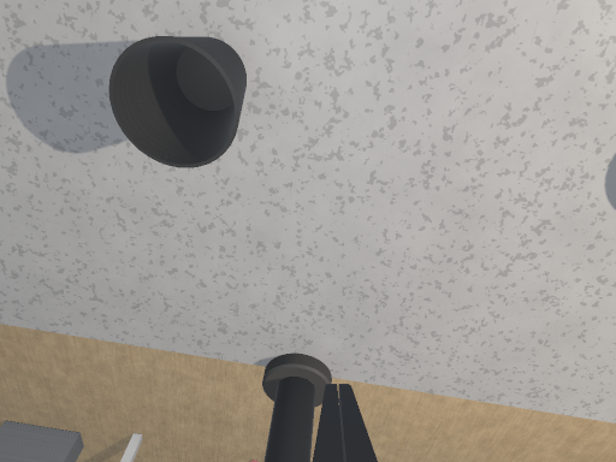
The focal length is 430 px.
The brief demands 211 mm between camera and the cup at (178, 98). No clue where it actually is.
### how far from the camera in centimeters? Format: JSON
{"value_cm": 37}

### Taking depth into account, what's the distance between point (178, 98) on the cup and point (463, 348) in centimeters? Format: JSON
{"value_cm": 42}

